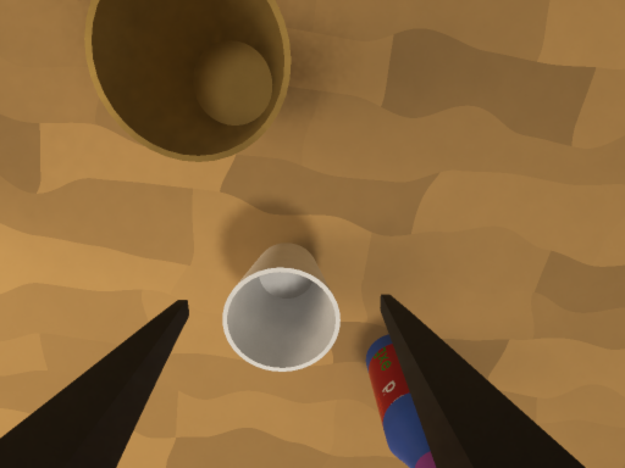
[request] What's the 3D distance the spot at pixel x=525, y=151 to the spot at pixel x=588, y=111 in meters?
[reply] Around 0.055m.
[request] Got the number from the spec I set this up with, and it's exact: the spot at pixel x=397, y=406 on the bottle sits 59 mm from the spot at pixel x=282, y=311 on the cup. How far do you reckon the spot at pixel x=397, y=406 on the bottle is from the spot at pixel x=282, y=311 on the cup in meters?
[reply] I'll go with the given 0.059m.
